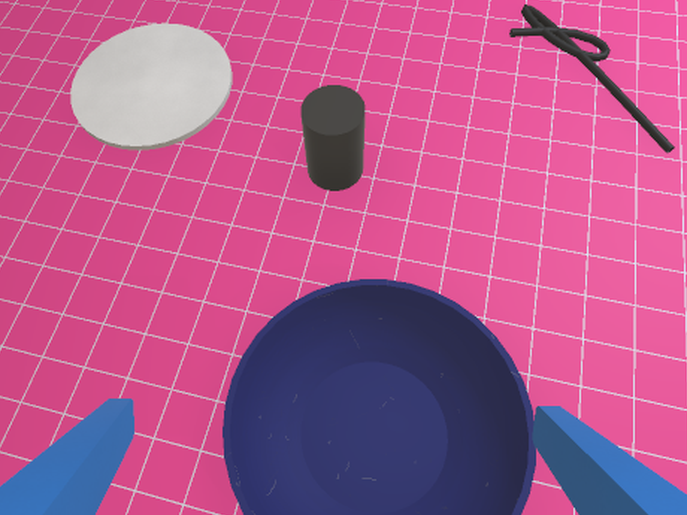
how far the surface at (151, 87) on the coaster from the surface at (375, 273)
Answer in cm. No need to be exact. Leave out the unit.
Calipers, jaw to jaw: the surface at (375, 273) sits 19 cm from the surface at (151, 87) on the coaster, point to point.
19
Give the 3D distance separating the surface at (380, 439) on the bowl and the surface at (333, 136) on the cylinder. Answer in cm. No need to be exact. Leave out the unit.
15
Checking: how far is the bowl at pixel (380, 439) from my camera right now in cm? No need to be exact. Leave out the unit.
25
